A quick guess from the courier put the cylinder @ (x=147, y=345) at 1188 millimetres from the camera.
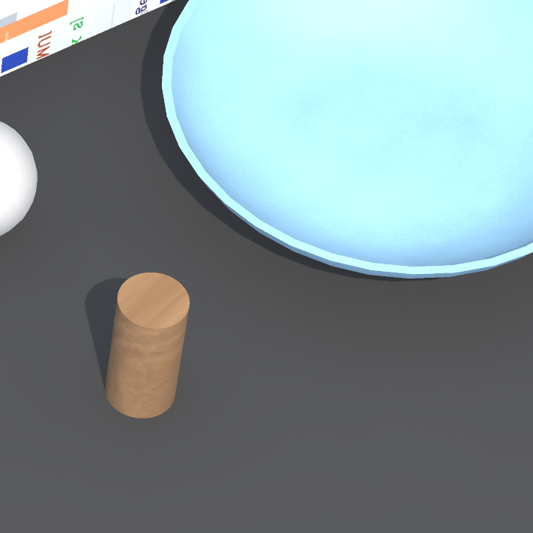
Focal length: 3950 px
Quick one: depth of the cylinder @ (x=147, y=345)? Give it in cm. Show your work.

True size ≈ 2.1 cm
Edge pixels: (112, 340), (182, 350)
Size in the image = √((182 - 112)² + (350 - 340)²) = 71 px
Distance = focal length × true size / size in the image = 3950 × 2.1 / 71 = 116.8 cm
